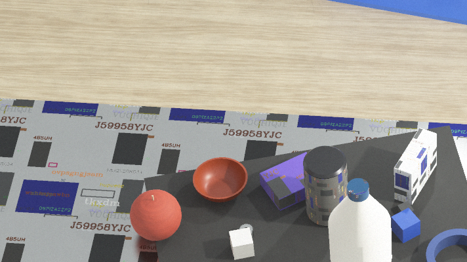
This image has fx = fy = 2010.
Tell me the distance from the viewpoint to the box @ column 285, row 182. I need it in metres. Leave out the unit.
3.13
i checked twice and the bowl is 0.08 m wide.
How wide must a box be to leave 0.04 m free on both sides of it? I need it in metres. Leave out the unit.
0.16
